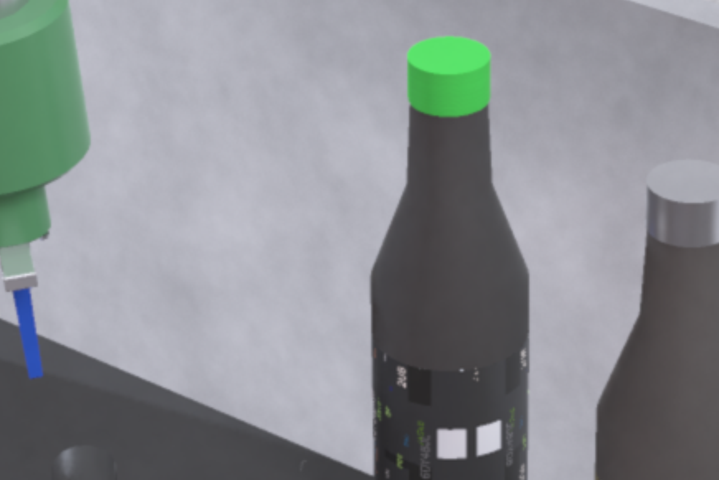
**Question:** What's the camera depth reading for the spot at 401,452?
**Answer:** approximately 119.3 cm

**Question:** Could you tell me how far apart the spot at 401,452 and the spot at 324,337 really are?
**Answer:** approximately 40.2 cm

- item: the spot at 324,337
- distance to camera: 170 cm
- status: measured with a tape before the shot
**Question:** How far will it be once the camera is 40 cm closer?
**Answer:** 130 cm

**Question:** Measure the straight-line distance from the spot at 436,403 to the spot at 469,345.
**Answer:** approximately 3 cm

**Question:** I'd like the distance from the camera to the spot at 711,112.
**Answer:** approximately 146.6 cm

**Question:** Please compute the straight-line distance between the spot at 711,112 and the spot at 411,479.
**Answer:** approximately 28.4 cm

